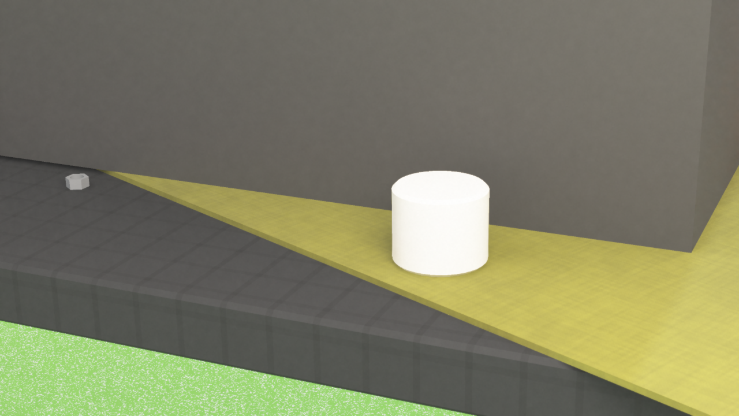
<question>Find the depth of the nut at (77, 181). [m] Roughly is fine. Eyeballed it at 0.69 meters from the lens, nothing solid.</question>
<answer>0.57 meters</answer>
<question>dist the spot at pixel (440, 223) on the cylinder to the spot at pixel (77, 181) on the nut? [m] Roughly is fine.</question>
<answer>0.21 meters</answer>
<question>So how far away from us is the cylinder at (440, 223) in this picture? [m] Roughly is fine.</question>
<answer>0.45 meters</answer>
